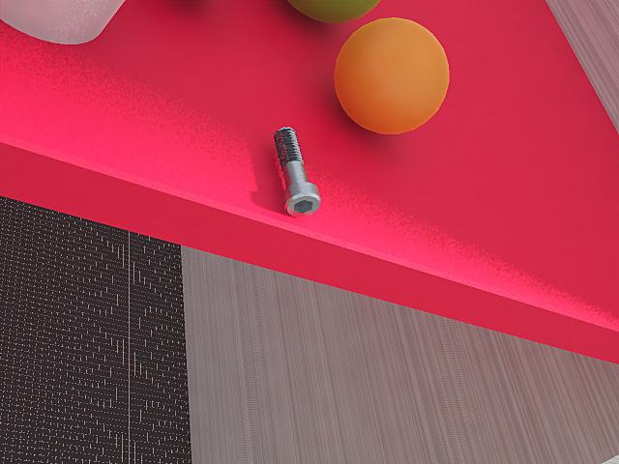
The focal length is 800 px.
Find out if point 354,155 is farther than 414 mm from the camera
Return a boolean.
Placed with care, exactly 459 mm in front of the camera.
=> true
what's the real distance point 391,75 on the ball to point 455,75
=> Straight line: 191 mm.
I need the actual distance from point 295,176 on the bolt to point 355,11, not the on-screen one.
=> 163 mm
